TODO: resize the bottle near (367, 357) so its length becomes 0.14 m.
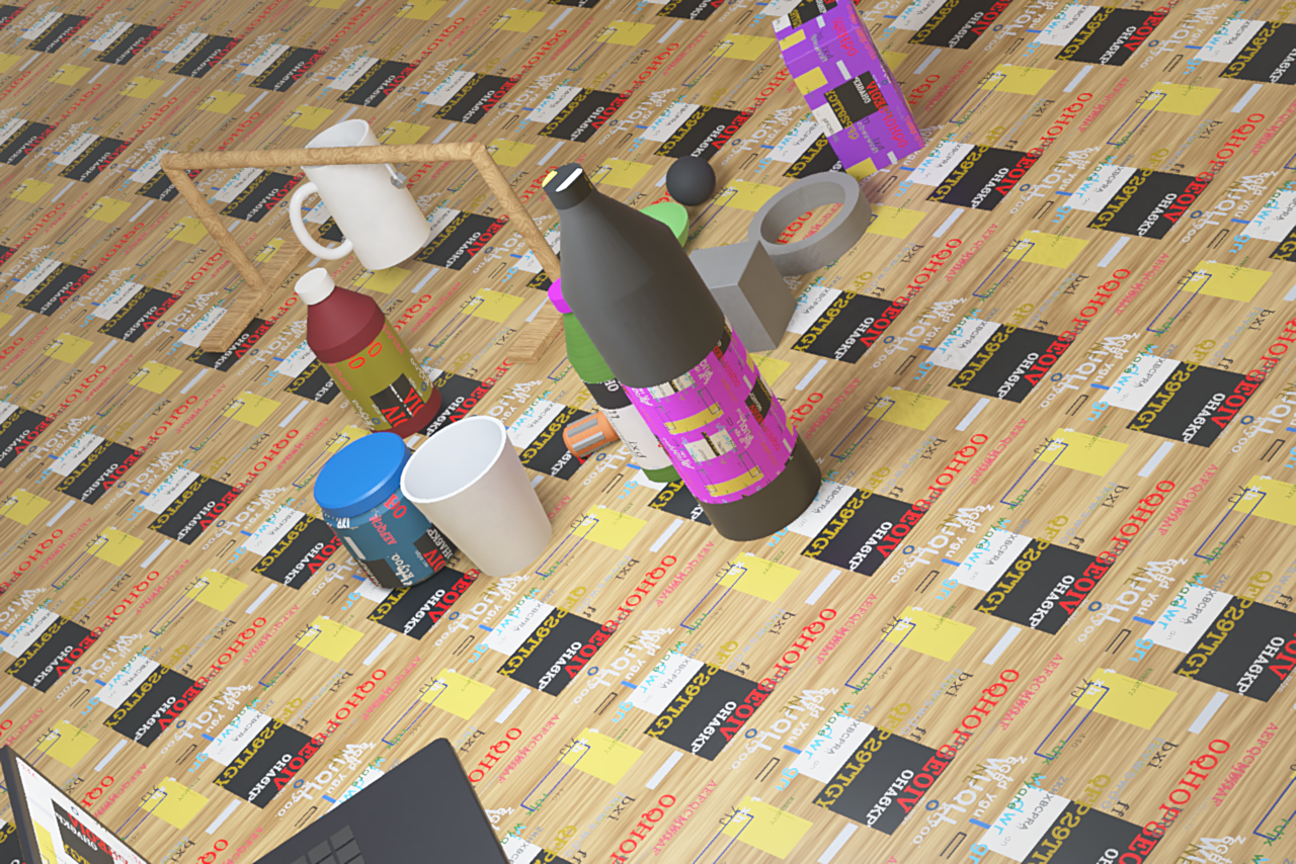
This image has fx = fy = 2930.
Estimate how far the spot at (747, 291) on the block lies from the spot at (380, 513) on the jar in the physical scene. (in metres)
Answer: 0.33
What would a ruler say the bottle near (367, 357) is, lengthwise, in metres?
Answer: 0.16
